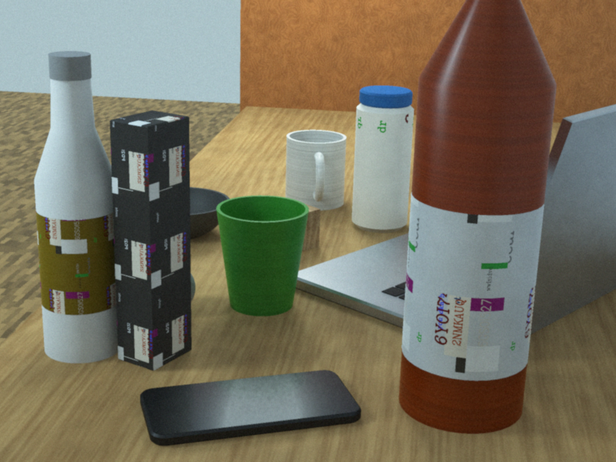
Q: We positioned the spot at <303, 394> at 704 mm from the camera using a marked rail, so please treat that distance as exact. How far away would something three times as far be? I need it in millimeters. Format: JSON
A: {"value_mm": 2112}
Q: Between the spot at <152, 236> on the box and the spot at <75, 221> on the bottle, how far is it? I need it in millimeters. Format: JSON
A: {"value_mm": 58}
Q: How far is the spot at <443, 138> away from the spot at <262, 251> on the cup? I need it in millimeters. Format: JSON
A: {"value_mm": 252}
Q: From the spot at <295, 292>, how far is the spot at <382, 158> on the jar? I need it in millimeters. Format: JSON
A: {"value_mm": 214}
